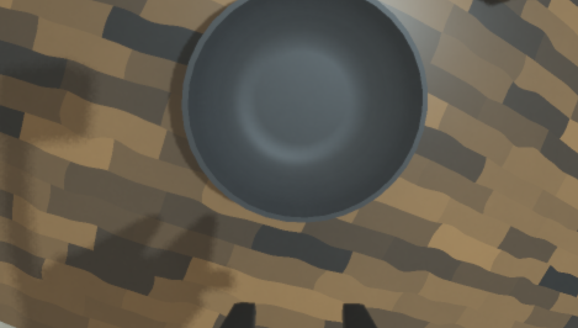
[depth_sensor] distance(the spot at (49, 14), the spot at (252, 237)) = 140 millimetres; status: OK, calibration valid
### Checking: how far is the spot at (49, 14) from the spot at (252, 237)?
140 millimetres

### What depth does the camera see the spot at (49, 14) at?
That's 157 millimetres.

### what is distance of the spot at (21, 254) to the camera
The depth is 187 millimetres.

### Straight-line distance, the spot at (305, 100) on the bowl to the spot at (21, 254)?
164 millimetres

